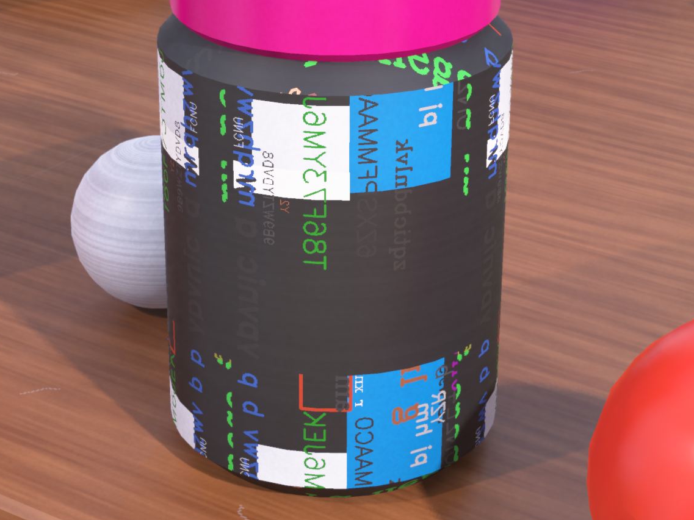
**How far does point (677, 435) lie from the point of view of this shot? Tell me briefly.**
Its depth is about 32.8cm.

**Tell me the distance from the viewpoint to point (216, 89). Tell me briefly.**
The depth is 36.5cm.

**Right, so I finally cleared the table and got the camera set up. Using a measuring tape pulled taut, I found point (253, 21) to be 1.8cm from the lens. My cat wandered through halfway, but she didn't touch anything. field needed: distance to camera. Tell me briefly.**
It looks closer to 35.8cm, so I'd double-check that 1.8cm.

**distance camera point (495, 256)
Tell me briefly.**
Depth: 39.6cm.

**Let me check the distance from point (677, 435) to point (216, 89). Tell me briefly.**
Roughly 10.9cm in a straight line.

